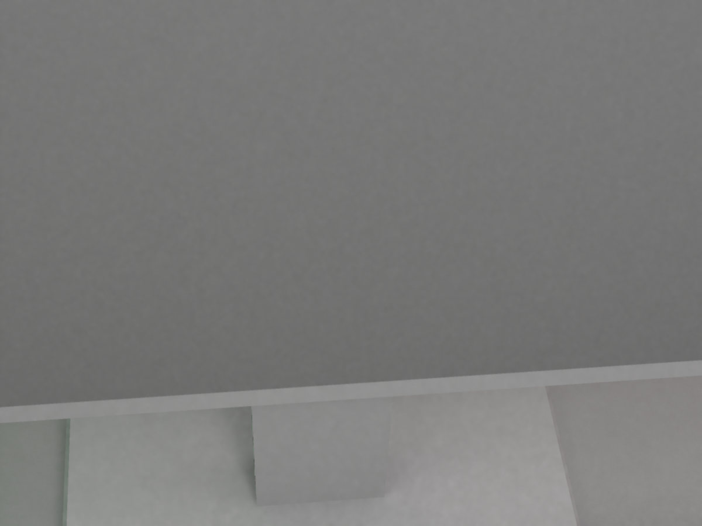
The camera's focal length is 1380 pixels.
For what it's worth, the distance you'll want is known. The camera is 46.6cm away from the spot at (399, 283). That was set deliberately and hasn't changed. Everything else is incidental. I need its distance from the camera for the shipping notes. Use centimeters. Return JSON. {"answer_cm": 46.6}
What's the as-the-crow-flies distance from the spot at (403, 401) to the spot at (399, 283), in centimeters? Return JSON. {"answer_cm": 17.1}
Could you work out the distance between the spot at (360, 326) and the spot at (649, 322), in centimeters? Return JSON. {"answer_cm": 10.6}
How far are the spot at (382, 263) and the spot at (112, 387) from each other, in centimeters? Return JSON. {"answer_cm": 11.3}
